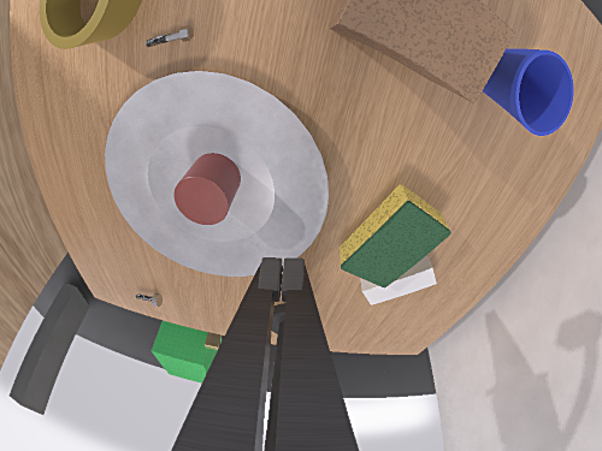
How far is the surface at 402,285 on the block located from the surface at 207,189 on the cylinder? Around 0.27 meters
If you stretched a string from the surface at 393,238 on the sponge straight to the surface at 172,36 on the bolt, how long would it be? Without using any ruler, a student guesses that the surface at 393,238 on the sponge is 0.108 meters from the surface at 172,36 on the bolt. Around 0.283 meters
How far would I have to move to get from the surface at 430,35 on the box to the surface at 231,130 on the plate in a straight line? Around 0.182 meters
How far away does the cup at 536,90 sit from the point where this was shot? Around 0.142 meters
